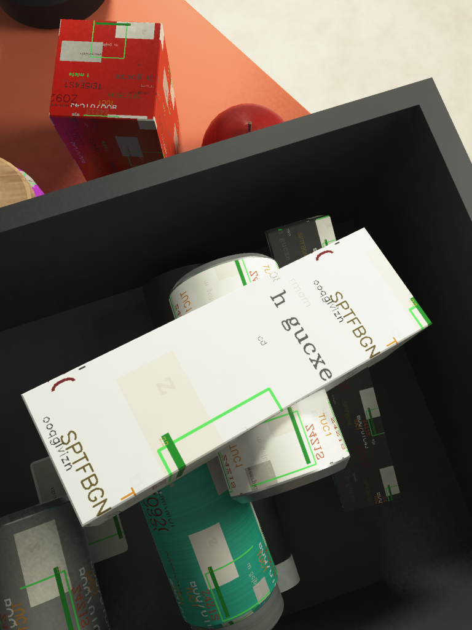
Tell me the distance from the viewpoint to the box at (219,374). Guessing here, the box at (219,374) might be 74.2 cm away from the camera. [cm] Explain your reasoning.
True size ≈ 6.4 cm
Edges: (199, 308), (257, 425)
Size in the image = √((257 - 199)² + (425 - 308)²) = 131 px
Focal length ≈ 540 px
Distance from the camera = focal length × true size / size in the image = 540 × 6.4 / 131 = 26.4 cm
